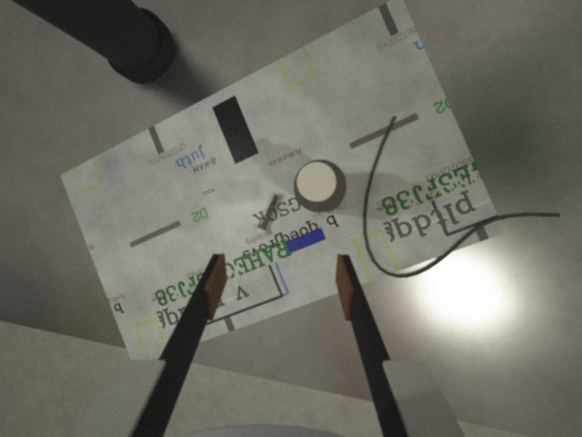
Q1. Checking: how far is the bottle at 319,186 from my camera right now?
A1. Approximately 21 centimetres

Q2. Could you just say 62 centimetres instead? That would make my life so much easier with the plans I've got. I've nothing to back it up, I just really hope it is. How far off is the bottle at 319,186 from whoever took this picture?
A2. Approximately 21 centimetres

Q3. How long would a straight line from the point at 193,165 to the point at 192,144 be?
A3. Approximately 2.8 centimetres

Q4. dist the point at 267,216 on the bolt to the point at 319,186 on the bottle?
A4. Approximately 14.5 centimetres

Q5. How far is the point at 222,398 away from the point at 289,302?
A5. Approximately 120.7 centimetres

